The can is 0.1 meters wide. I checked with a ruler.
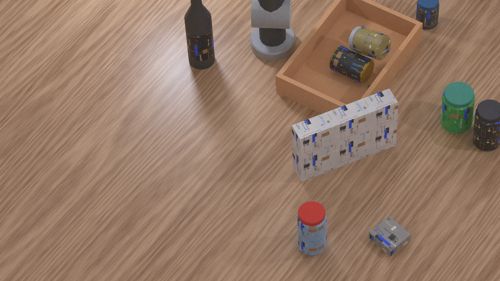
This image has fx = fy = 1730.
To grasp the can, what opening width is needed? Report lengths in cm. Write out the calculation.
Actual size ≈ 10.0 cm (your figure)
Answer: 10.0 cm
